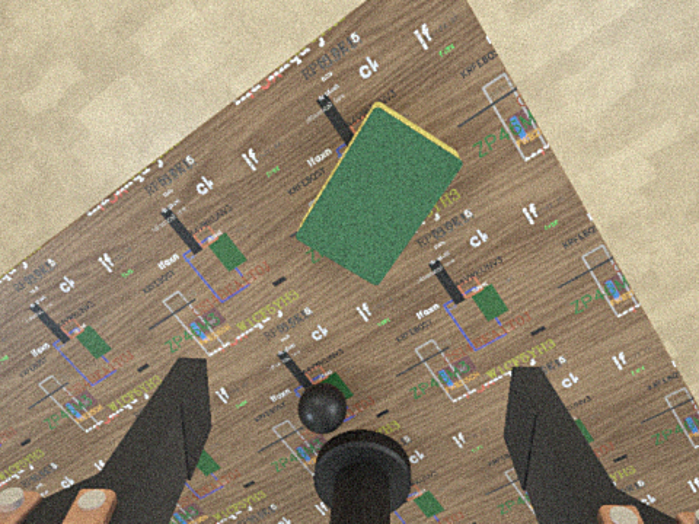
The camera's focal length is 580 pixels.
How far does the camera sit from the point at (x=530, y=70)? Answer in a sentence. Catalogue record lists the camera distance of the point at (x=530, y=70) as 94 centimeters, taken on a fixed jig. The answer is 94 centimeters.
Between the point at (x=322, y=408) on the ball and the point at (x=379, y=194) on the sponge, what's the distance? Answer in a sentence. It comes to 15.7 centimeters.
